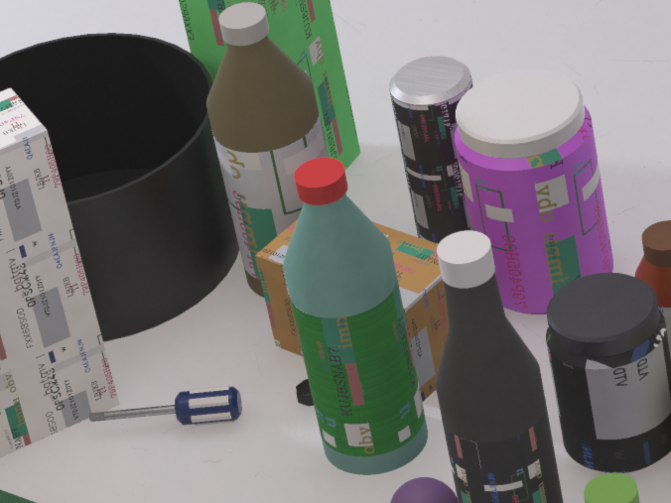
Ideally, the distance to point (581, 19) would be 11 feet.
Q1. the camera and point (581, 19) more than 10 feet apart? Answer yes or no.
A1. No.

